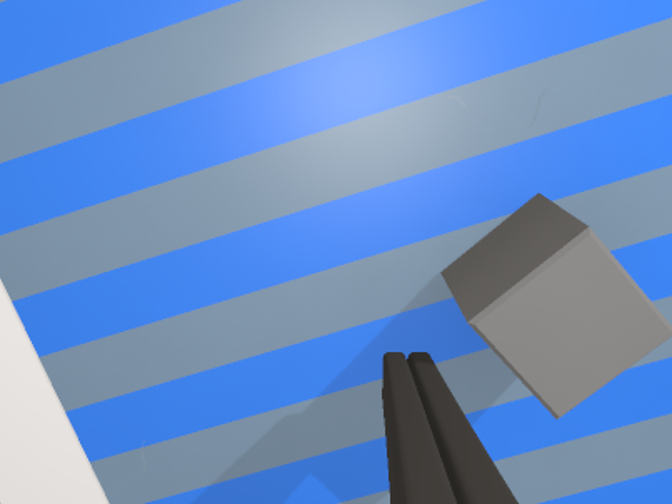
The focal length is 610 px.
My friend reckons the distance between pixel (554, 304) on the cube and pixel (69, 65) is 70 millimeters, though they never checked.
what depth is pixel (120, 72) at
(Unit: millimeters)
about 170 millimeters
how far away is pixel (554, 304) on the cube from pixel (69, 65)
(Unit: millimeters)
about 146 millimeters
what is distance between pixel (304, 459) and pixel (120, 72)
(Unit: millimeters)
about 138 millimeters
